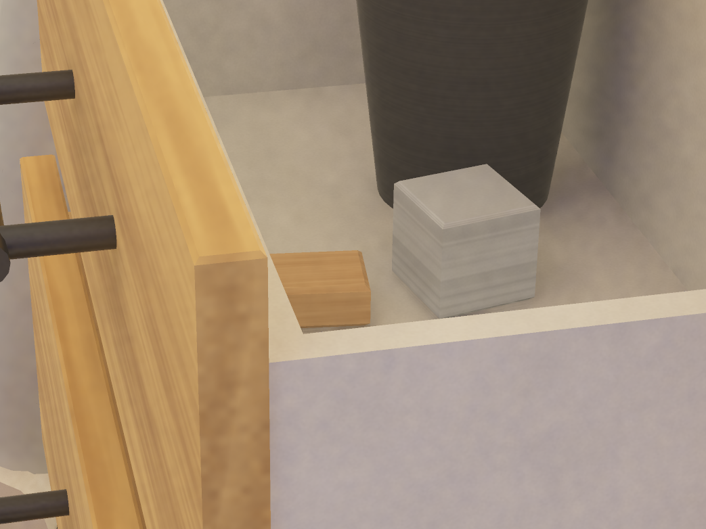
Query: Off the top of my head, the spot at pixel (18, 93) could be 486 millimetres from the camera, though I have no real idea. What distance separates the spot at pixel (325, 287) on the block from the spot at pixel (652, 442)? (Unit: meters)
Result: 0.174 m.
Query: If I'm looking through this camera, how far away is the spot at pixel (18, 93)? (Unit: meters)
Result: 0.505 m.
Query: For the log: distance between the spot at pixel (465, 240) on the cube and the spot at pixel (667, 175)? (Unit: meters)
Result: 0.07 m.
